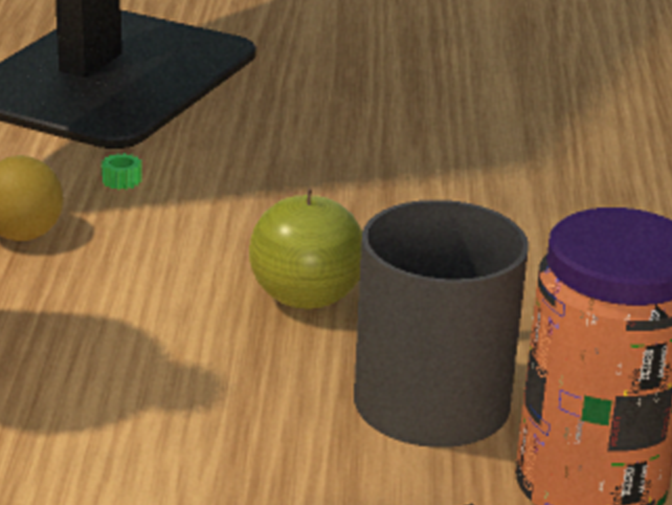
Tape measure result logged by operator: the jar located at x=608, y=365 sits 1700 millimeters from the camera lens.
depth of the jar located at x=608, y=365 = 1700 millimeters
